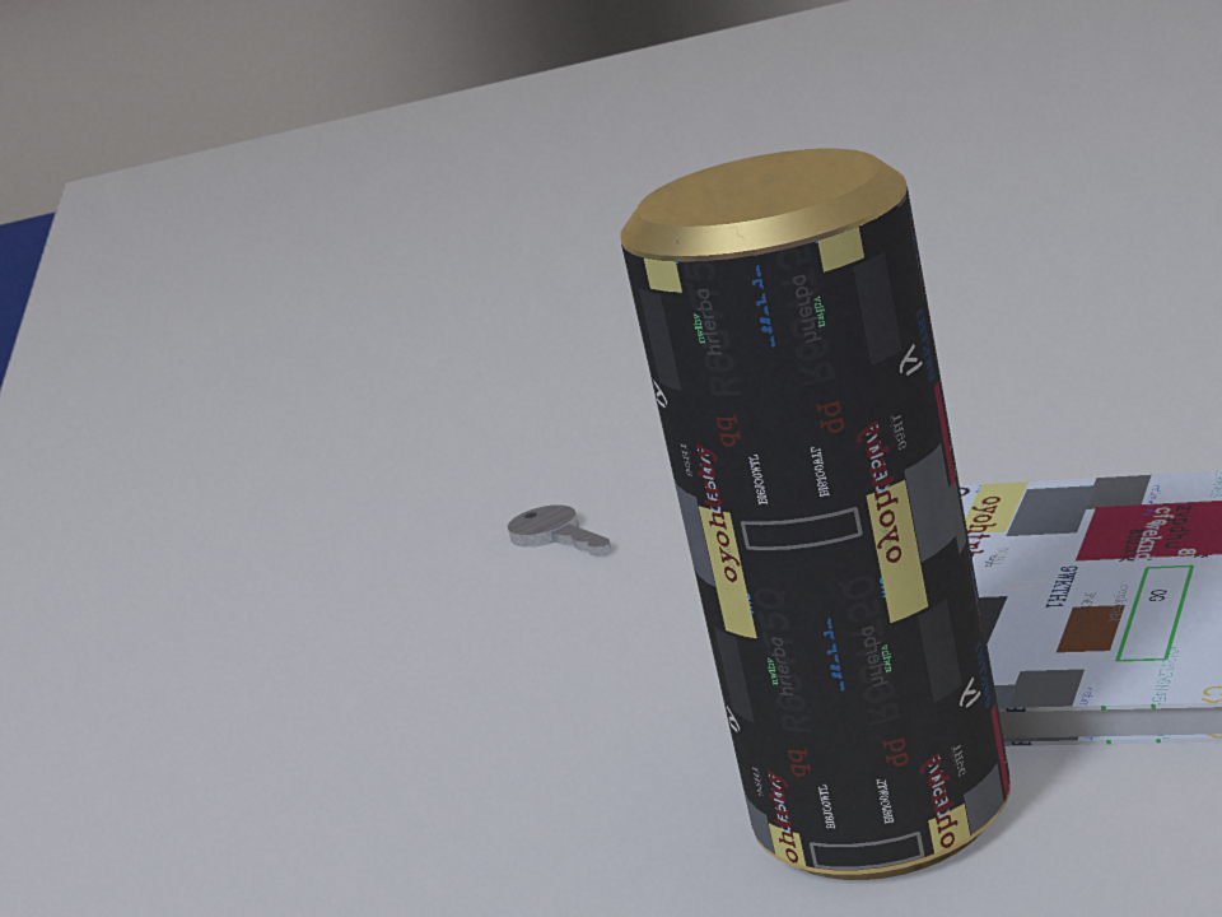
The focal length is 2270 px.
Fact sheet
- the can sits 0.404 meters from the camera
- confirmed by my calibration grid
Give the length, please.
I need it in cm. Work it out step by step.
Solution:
Distance ≈ 40.4 cm, as given
Opposite edges: (751, 156), (911, 871)
Span in the image = sqrt((911 - 751)^2 + (871 - 156)^2) = 733 px
Physical span = distance * span in the image / focal length = 40.4 * 733 / 2270 = 13.0 cm
